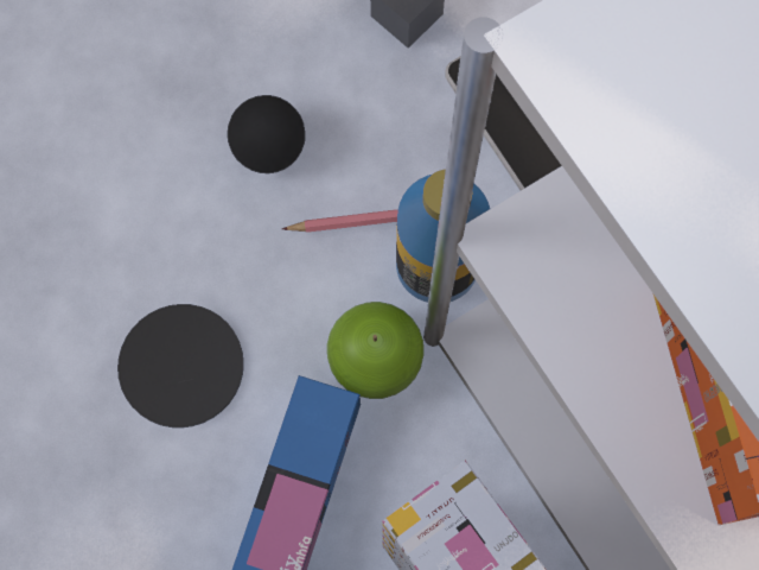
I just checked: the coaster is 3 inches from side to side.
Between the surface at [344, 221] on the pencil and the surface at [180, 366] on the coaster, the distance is 5 inches.
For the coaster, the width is 3 inches.
